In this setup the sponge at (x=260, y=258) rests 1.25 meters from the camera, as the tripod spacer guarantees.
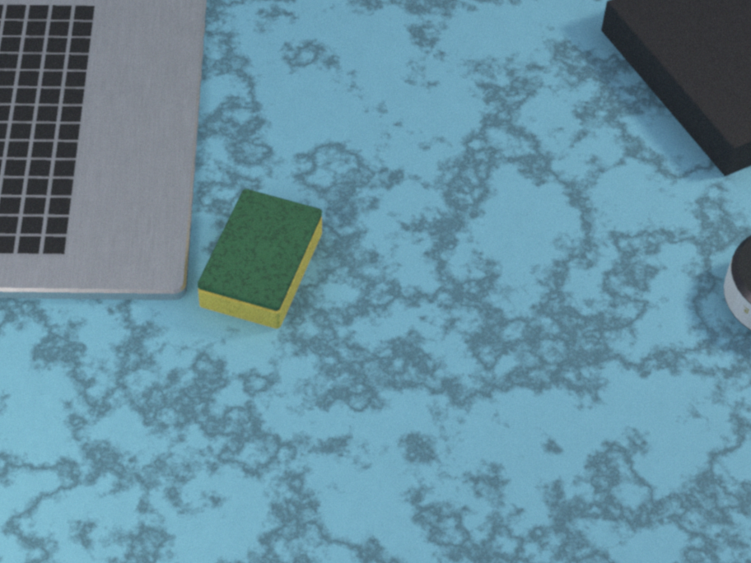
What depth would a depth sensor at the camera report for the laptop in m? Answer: approximately 1.34 meters
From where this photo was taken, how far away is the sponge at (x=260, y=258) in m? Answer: 1.25 meters
